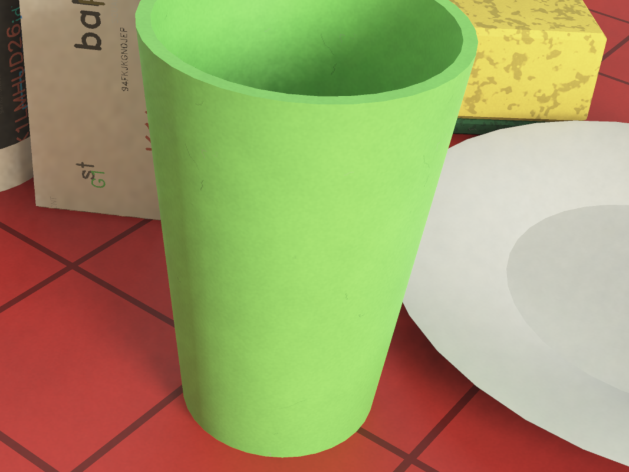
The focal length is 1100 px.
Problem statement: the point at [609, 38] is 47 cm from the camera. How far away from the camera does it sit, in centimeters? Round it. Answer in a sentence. The camera is 47 cm from the point at [609, 38].
